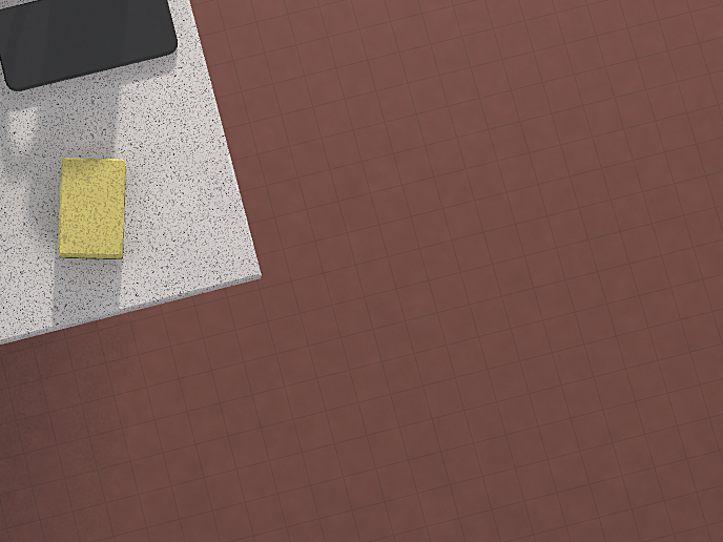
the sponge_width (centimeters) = 6
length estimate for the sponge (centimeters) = 9
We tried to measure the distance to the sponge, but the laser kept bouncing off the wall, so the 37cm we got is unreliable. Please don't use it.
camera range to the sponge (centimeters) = 172
